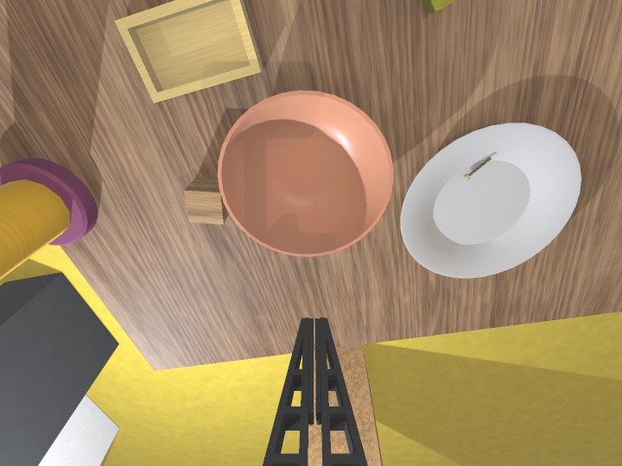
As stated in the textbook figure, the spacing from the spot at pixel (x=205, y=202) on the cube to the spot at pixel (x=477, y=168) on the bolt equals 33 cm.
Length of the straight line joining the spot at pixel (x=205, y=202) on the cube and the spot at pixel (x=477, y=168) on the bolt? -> 33 cm, going by the figure you gave.
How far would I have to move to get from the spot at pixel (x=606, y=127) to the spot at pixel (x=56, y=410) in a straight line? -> Straight line: 230 cm.
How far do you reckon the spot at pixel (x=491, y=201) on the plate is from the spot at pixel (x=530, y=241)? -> 8.5 cm
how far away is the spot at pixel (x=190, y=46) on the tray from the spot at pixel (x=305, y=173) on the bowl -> I get 18.1 cm.
